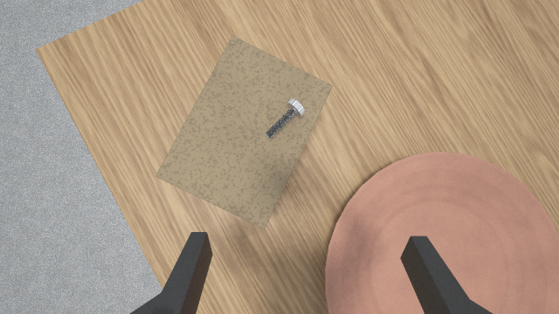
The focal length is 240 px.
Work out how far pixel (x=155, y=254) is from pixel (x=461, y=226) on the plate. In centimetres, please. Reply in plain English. I'd say 33 centimetres.
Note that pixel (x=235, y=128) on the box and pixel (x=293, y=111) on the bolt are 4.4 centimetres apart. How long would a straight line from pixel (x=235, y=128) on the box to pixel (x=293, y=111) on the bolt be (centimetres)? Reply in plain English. It's 4.4 centimetres.
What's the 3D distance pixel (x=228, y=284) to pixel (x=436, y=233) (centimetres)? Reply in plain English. It comes to 23.2 centimetres.
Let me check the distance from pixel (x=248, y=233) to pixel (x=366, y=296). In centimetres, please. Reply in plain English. Straight line: 14 centimetres.
